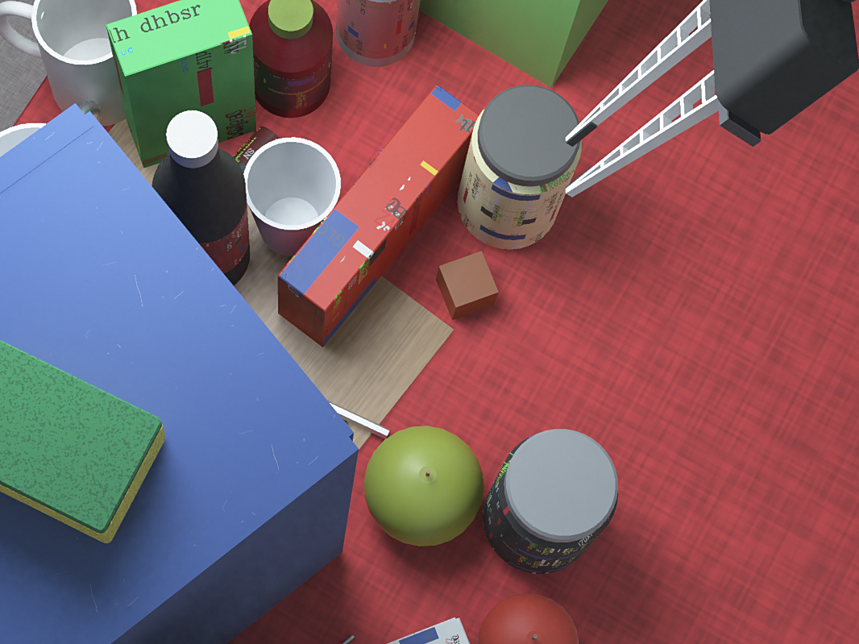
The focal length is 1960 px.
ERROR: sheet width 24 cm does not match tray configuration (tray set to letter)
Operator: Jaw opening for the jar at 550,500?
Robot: 7 cm
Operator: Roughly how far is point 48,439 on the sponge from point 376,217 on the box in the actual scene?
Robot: 39 cm
